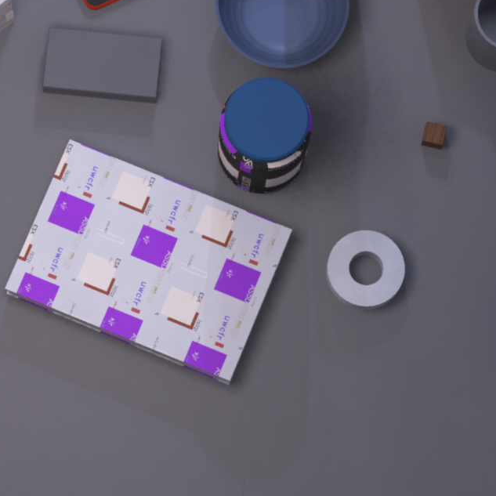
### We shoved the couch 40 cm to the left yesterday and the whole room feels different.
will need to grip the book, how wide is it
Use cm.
16 cm

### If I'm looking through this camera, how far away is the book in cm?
245 cm

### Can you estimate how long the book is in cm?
22 cm

